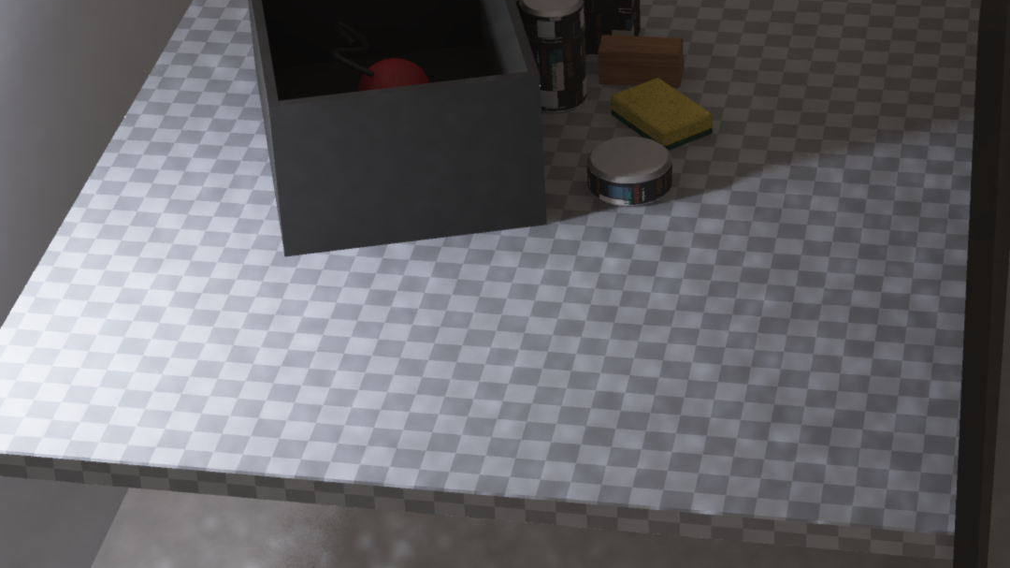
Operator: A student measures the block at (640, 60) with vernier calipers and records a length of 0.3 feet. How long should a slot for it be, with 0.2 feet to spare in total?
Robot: It works out to 0.5 feet.
